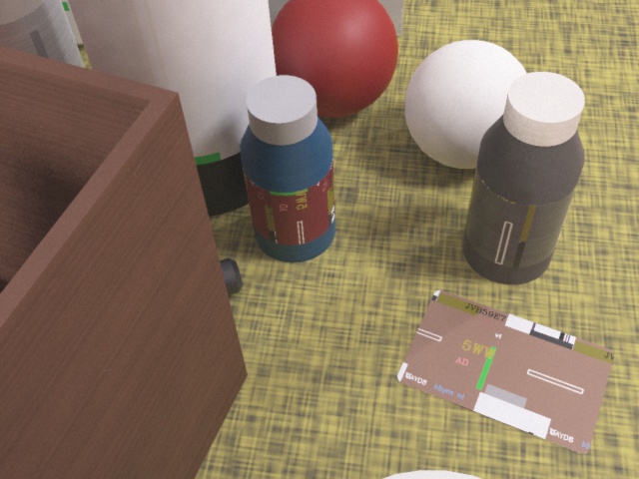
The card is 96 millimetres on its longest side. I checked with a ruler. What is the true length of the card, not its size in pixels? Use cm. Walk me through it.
Physical size = 9.6 cm (your figure)
No estimate is needed, so the answer is 9.6 cm.
